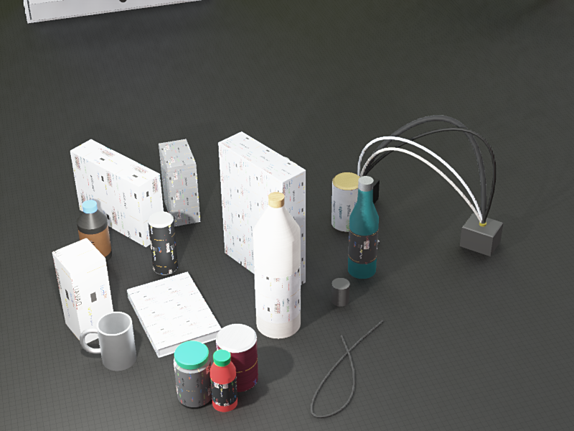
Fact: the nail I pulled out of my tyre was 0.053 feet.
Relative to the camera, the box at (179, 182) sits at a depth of 7.2 feet.
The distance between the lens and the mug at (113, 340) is 6.1 feet.
